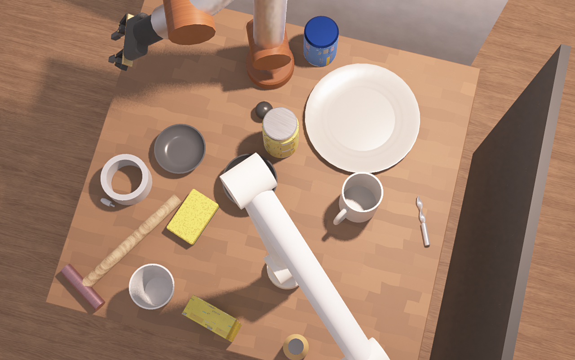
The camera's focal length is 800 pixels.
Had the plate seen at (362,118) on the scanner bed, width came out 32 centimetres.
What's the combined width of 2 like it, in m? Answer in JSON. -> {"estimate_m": 0.64}
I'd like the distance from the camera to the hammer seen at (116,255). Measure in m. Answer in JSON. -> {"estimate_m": 2.13}
